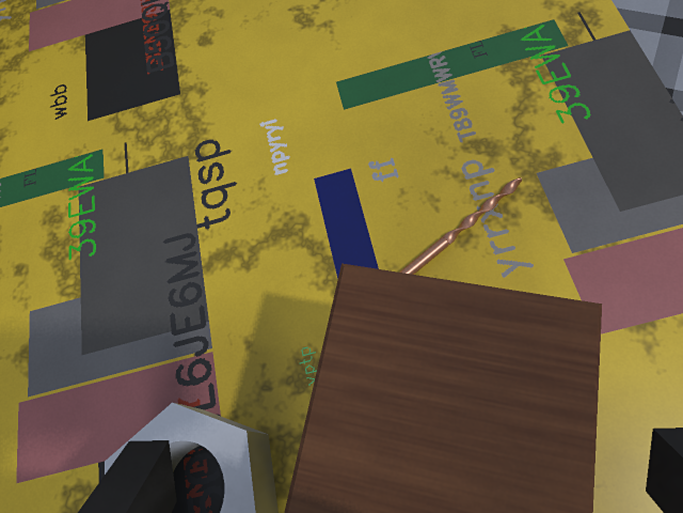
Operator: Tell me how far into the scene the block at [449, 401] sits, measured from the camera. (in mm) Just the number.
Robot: 95
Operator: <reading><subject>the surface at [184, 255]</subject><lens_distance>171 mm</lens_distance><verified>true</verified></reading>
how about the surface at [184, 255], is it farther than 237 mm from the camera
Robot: no
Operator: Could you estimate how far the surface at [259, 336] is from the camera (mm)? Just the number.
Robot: 157
